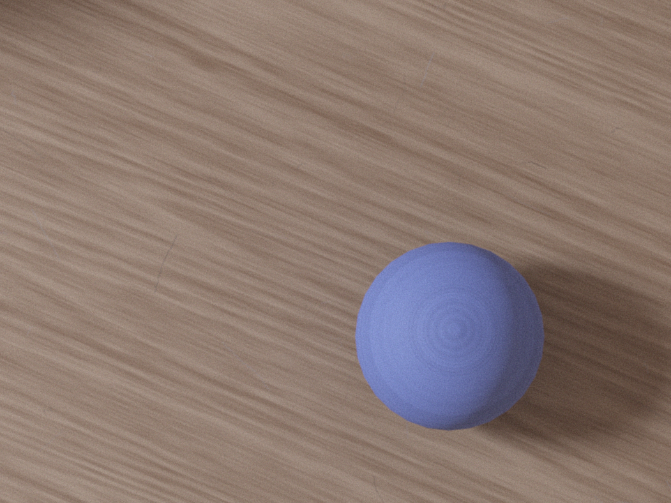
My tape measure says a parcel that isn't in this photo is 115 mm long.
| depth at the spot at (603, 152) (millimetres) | 795 |
